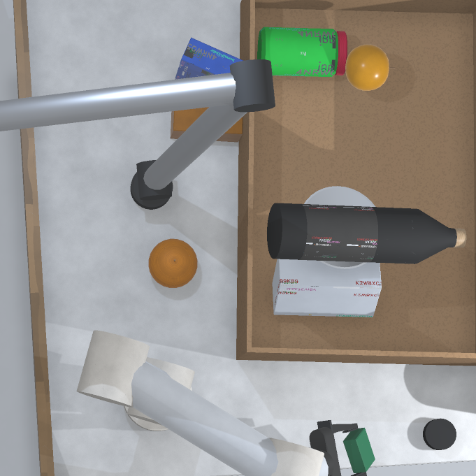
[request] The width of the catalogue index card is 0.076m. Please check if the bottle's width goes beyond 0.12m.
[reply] No.
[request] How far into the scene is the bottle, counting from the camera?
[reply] 3.18m.
